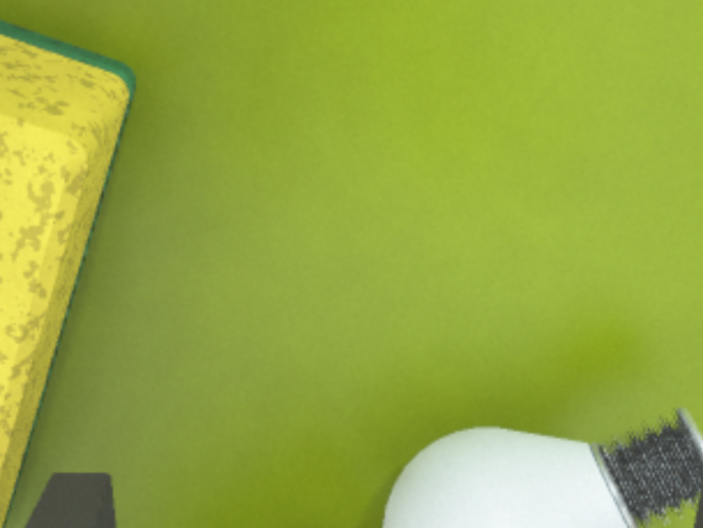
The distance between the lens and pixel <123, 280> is 16.6 centimetres.
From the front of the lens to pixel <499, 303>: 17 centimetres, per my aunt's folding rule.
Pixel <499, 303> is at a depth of 17 centimetres.
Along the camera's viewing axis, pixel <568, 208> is 16.2 centimetres out.
